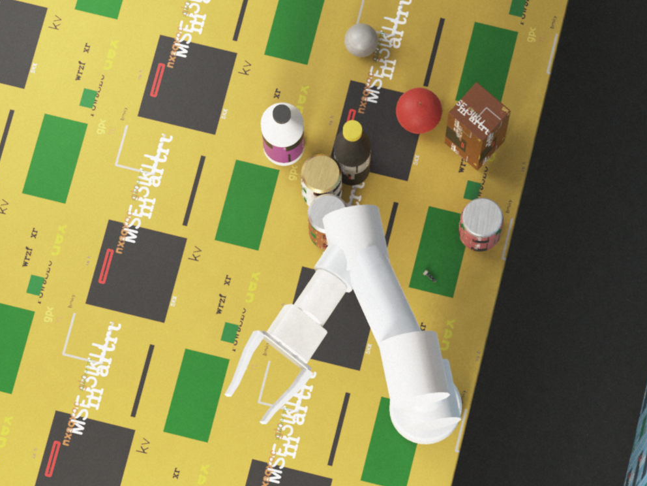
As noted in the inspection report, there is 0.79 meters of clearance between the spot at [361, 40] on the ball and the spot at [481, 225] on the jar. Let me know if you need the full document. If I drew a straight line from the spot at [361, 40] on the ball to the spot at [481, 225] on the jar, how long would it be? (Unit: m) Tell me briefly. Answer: From what you told me, 0.79 meters.
